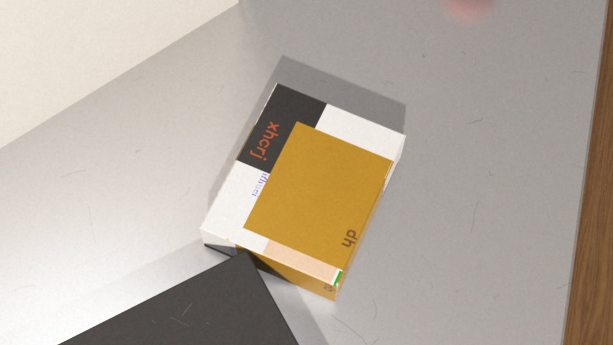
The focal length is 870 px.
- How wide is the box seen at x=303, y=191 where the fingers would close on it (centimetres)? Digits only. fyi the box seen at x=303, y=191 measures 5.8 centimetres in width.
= 5.8
